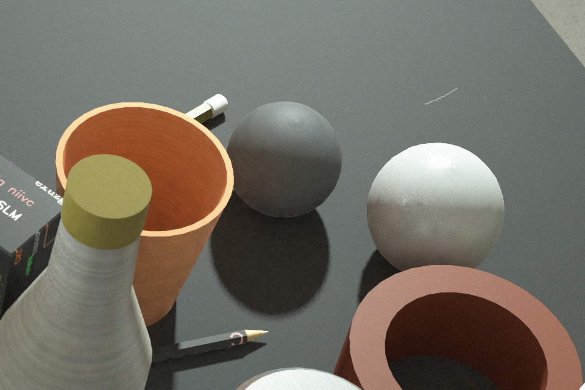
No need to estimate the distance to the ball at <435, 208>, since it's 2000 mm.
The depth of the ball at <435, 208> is 2000 mm.
